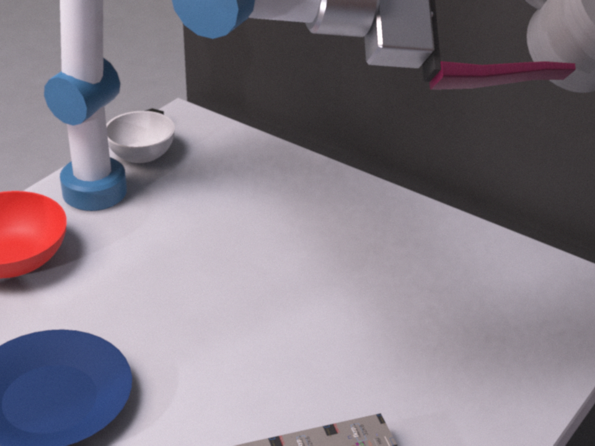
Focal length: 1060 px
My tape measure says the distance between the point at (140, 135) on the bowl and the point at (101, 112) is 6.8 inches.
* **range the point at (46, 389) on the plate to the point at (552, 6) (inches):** 23
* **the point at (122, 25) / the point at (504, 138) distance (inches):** 96
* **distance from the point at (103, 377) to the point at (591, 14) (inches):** 21.9
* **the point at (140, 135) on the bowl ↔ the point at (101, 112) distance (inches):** 6.8
